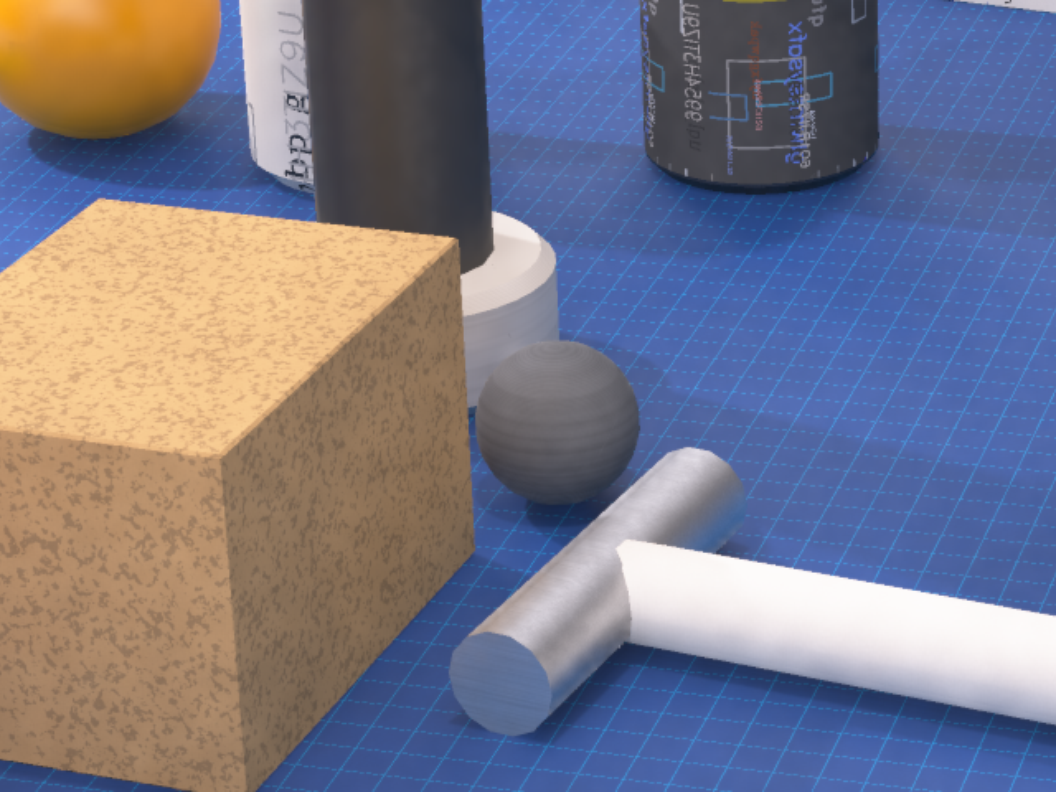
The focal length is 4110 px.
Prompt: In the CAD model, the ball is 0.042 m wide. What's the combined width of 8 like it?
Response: That would be 0.336 m.

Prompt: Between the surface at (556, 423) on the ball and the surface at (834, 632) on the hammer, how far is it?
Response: I get 0.119 m.

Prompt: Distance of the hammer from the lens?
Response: 0.958 m.

